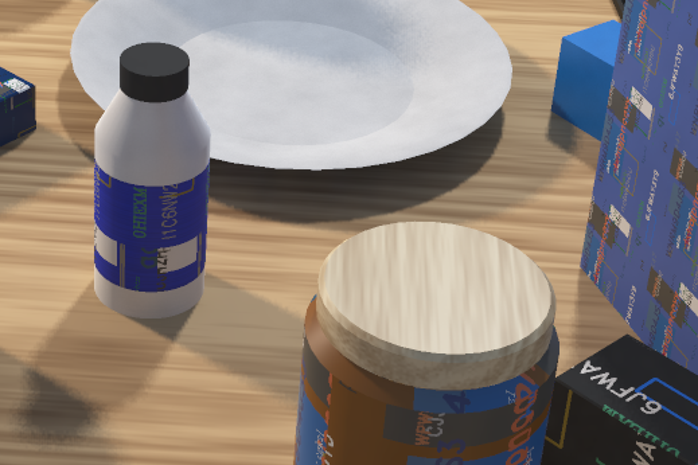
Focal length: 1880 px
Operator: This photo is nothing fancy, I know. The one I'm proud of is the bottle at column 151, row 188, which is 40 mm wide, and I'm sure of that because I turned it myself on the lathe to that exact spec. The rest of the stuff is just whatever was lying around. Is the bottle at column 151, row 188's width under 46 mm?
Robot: Yes.
